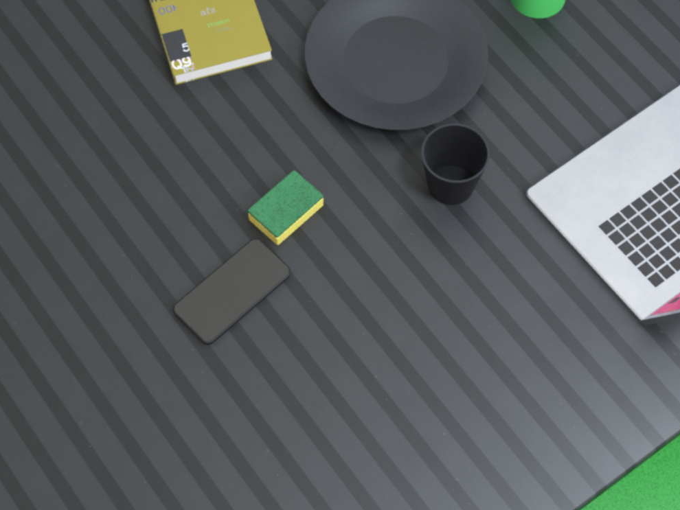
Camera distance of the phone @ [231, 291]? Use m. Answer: 1.8
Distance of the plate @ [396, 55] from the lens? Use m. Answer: 1.97
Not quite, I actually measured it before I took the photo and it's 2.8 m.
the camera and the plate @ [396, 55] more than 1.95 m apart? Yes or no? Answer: yes
